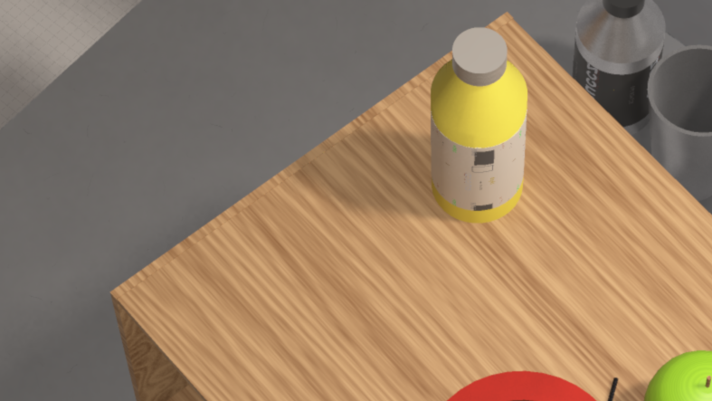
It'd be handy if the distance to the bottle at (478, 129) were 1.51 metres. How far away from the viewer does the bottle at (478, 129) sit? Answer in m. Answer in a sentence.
The bottle at (478, 129) has a depth from the camera of 1.48 metres.
